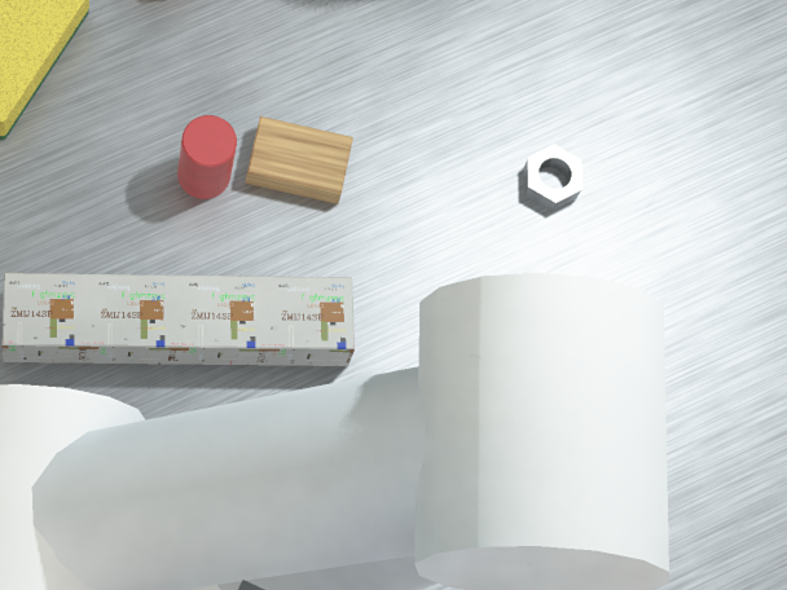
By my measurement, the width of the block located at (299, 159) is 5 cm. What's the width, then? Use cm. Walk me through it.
True span ~ 5.0 cm (given)
No estimate is needed, so the answer is 5.0 cm.
